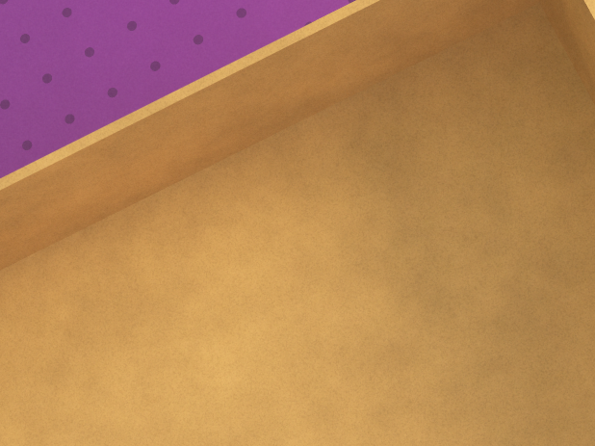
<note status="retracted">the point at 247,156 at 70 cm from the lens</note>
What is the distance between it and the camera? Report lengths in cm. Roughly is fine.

81 cm

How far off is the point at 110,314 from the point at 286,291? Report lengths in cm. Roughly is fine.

11 cm

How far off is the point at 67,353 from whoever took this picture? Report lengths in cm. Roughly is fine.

80 cm

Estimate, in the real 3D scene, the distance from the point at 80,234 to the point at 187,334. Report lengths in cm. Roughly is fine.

9 cm

